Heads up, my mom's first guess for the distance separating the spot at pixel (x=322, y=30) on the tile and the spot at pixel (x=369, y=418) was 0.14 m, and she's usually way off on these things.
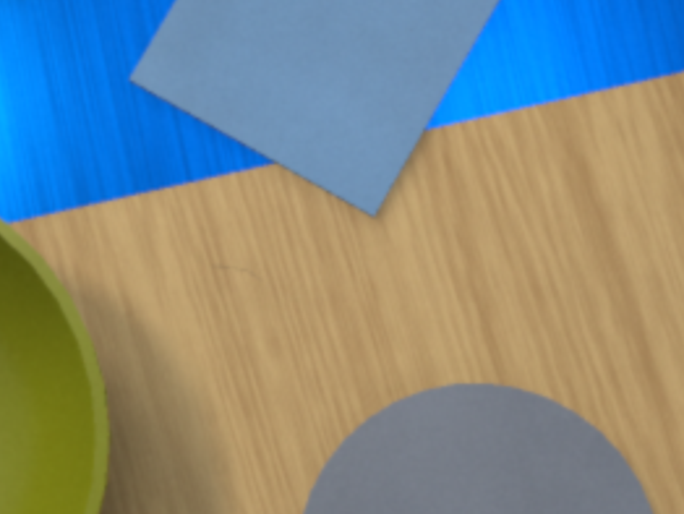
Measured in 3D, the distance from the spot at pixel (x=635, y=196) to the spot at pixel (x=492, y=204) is 0.04 m.
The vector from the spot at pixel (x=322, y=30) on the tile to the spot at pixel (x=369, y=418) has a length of 0.1 m.
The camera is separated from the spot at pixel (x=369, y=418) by 0.36 m.
